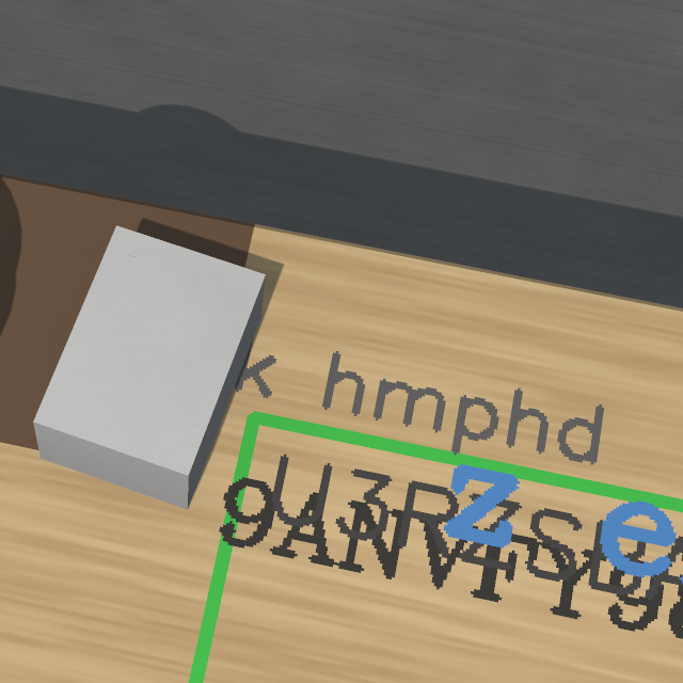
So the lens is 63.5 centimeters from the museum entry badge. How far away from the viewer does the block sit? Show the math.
Real size ≈ 6.2 cm
Edges: (104, 480), (192, 251)
Size in the image = √((192 − 104)² + (480 − 251)²) = 245 px
Focal length ≈ 1840 px
Distance from the camera = focal length × real size / size in the image = 1840 × 6.2 / 245 = 46.6 cm
